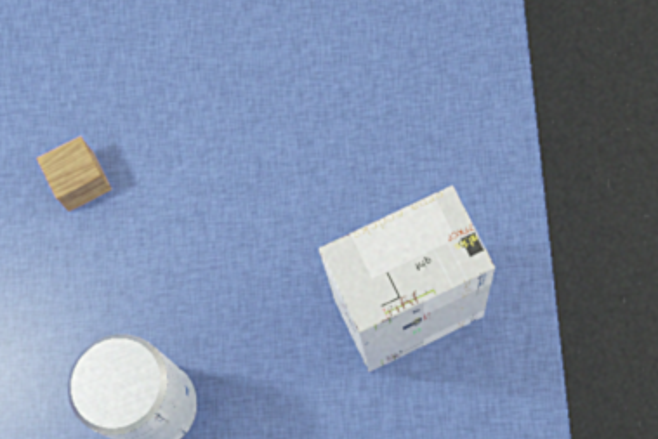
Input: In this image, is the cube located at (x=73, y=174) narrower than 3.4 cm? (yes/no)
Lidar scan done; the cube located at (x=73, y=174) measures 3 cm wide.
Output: yes
